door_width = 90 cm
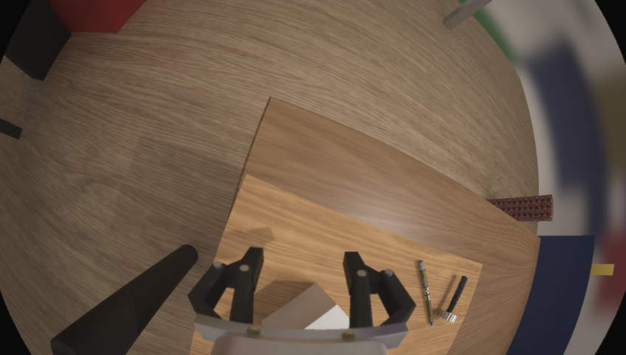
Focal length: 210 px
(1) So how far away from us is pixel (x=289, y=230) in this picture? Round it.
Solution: 17 cm
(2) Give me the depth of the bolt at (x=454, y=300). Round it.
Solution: 20 cm
